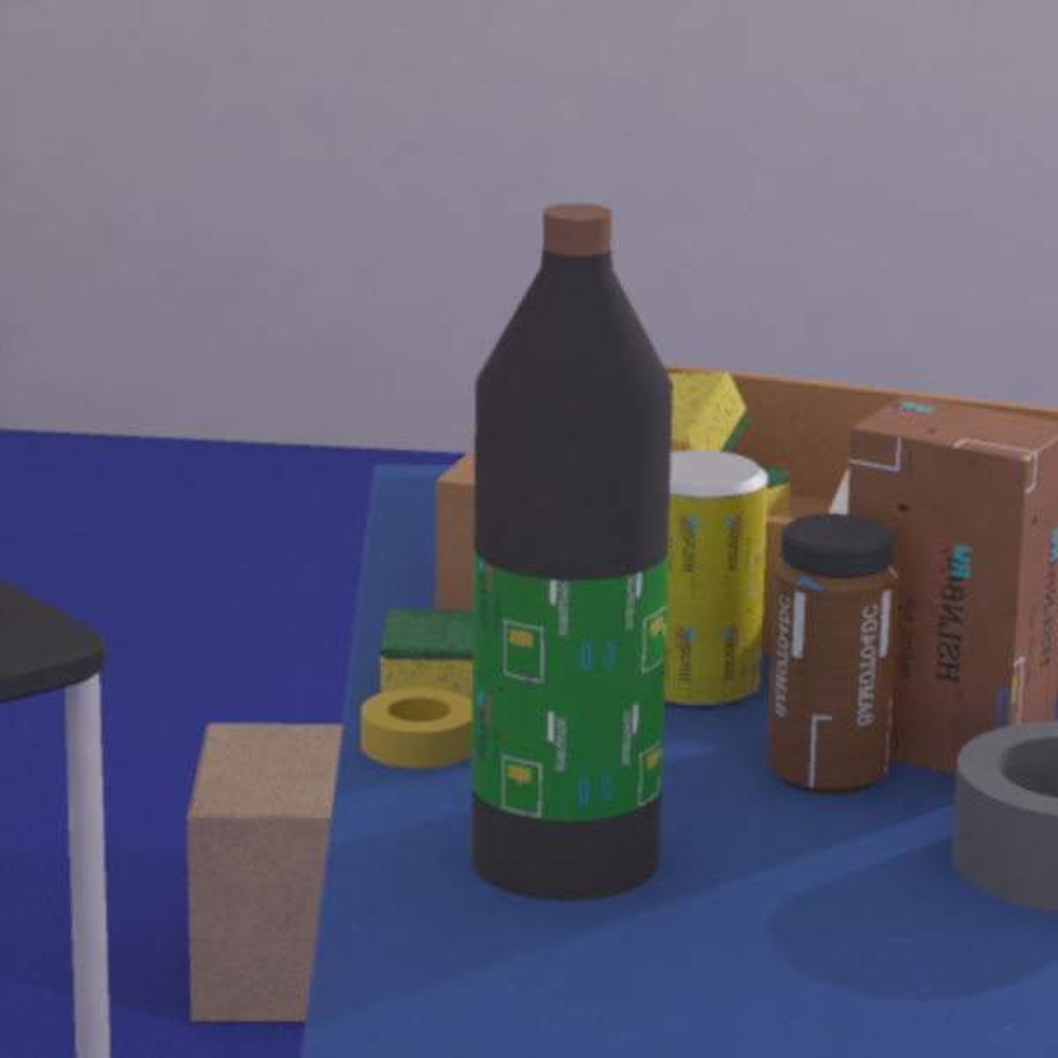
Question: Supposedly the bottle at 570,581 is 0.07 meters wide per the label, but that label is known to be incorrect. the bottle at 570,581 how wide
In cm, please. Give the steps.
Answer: Depth ~ 157.3 cm
Opposite edges: (475, 550), (667, 553)
Size in pixels = sqrt((667 - 475)**2 + (553 - 550)**2) = 192 px
Focal length ~ 3530 px
Physical size = depth * size in pixels / focal length = 157.3 * 192 / 3530 = 8.6 cm
